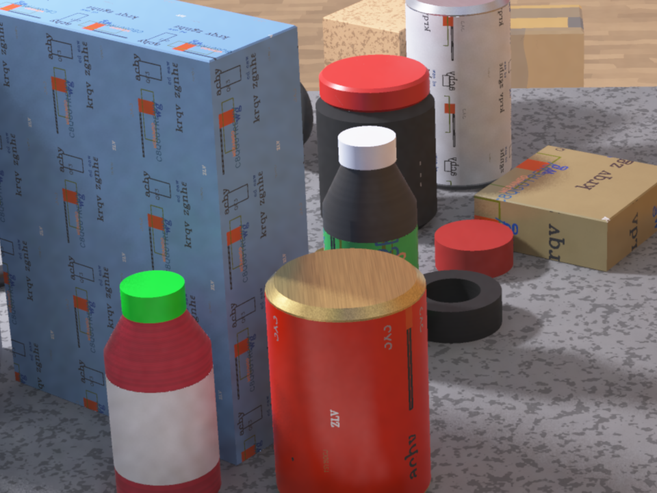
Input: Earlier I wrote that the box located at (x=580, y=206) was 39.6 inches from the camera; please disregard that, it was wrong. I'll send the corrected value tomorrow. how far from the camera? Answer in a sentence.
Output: The camera depth at the box located at (x=580, y=206) is 48 inches.
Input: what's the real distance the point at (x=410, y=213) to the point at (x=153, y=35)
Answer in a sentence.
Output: A string stretched from the point at (x=410, y=213) to the point at (x=153, y=35) would measure 7.3 inches.
